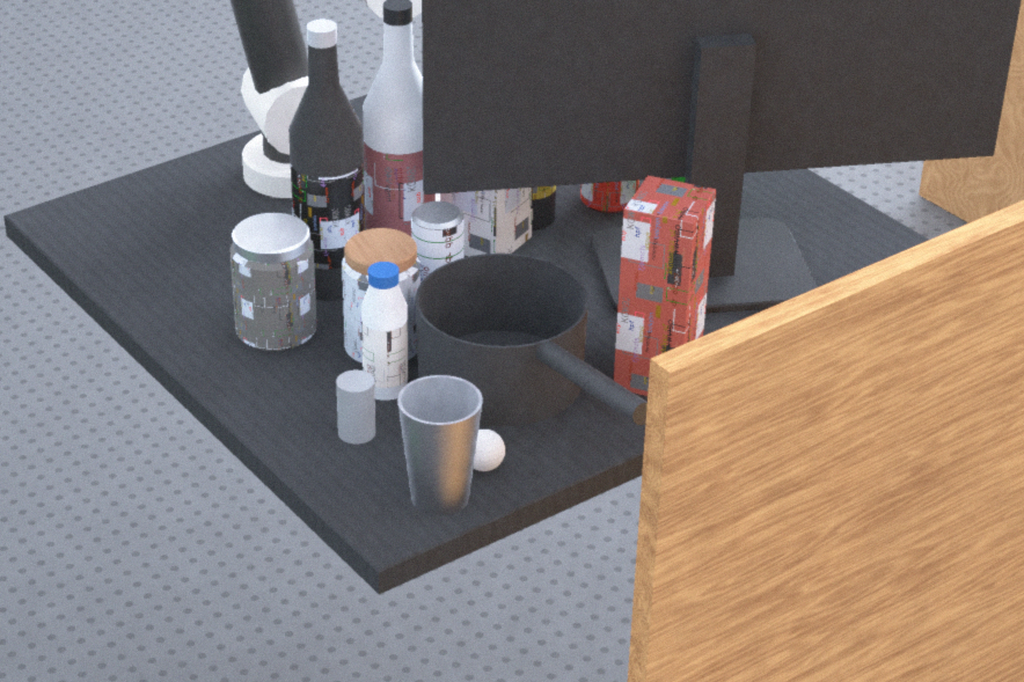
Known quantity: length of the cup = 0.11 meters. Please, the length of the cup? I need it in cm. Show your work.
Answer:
True span = 11.0 cm (as stated)
So the length is 11.0 cm.
